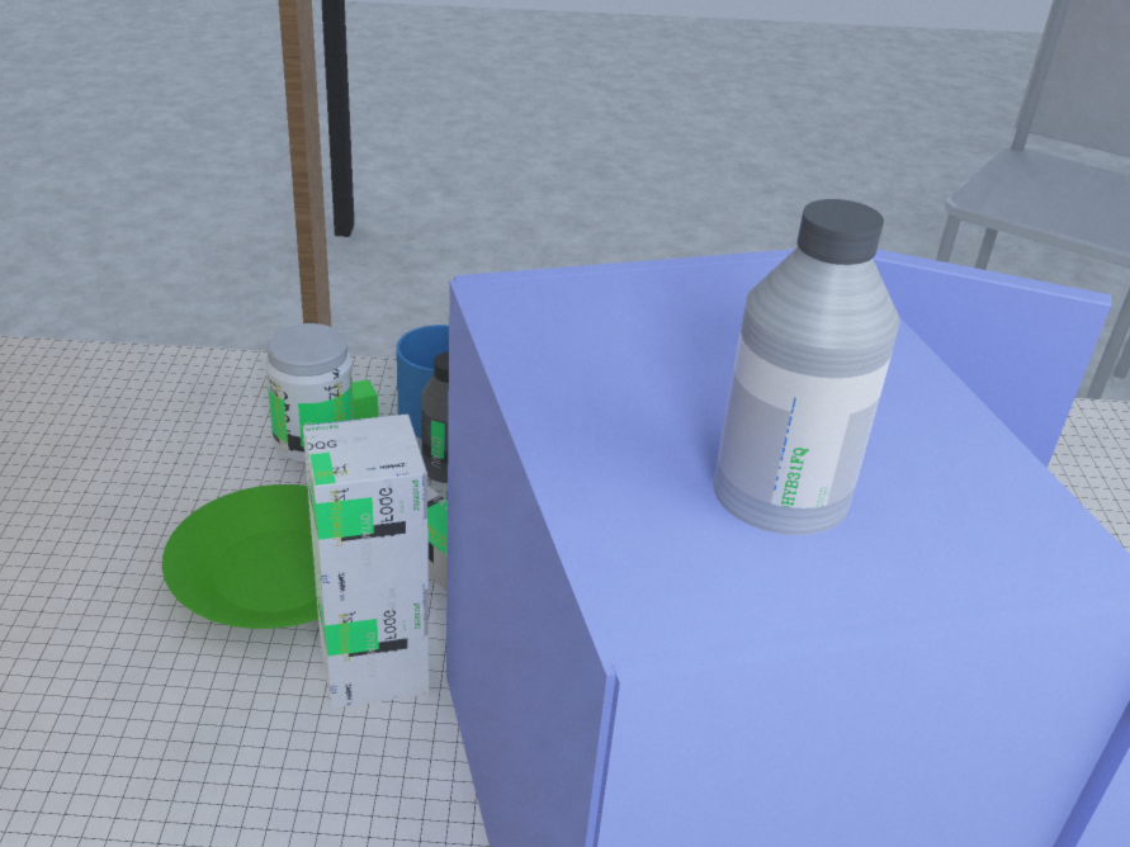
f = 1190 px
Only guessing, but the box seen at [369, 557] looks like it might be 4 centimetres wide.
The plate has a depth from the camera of 97.7 centimetres.
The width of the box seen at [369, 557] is 7.3 centimetres.
